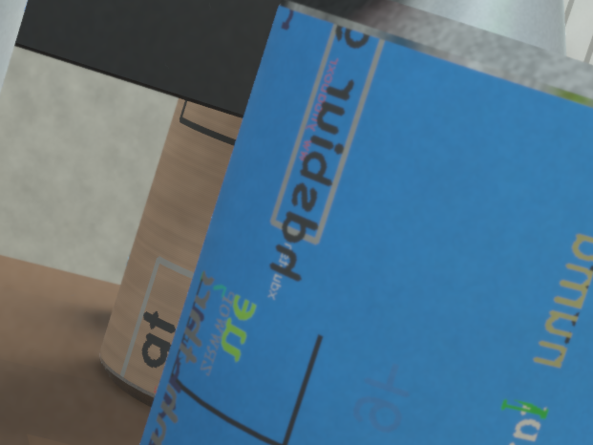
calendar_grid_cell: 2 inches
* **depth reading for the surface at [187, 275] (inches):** 18
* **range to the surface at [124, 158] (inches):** 149
